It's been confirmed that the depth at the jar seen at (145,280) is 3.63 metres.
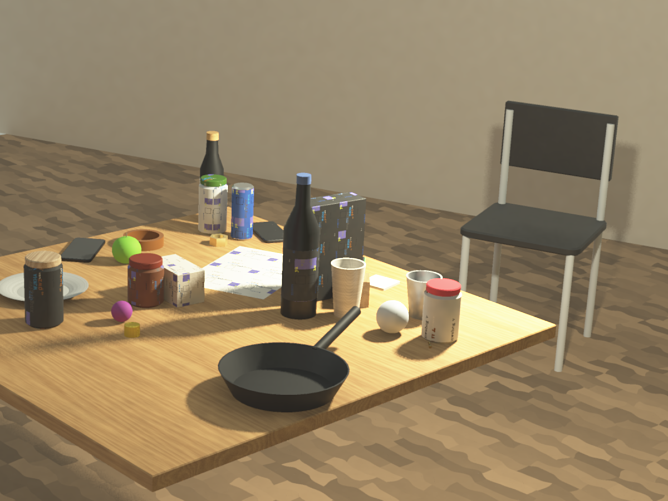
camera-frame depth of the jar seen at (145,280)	3.63 metres
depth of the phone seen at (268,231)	4.32 metres
